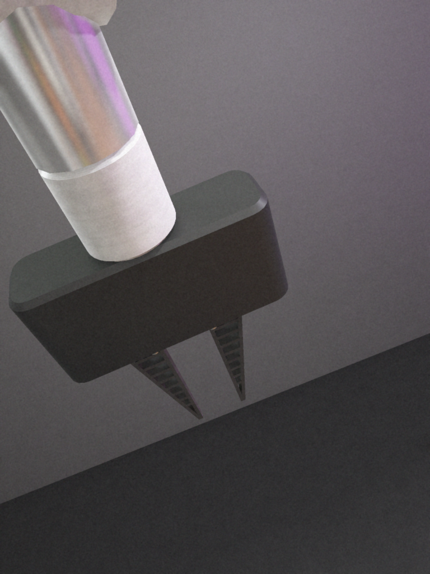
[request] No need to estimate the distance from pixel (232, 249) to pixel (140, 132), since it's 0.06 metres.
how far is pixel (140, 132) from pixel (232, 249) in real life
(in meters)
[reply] Straight line: 0.06 m.
